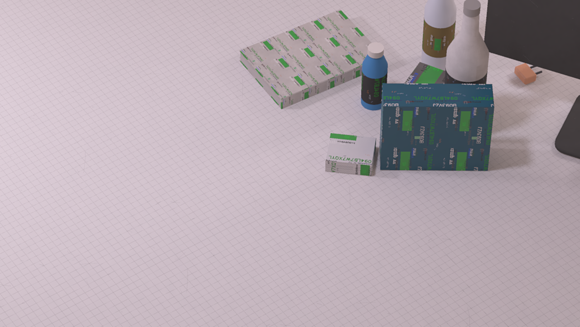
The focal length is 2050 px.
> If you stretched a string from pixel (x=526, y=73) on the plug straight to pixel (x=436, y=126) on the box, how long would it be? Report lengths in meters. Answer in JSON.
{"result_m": 0.3}
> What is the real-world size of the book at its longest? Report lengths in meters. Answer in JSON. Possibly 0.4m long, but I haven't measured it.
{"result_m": 0.2}
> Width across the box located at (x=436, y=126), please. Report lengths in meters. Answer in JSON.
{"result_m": 0.2}
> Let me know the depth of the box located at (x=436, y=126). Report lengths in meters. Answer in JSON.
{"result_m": 3.7}
